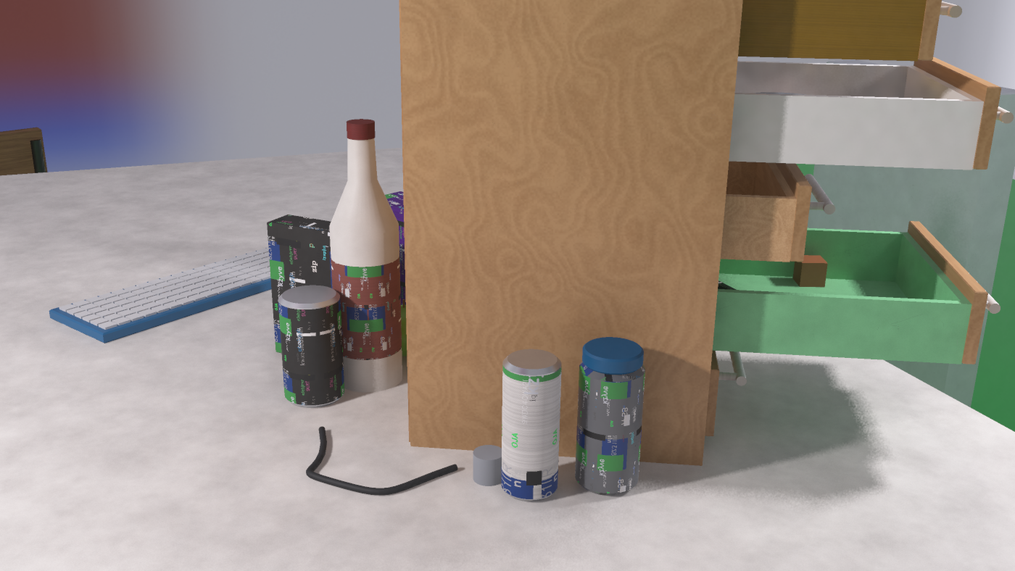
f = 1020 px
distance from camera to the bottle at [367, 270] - 1109 millimeters
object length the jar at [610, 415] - 147 millimeters
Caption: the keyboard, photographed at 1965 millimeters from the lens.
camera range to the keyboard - 1965 millimeters
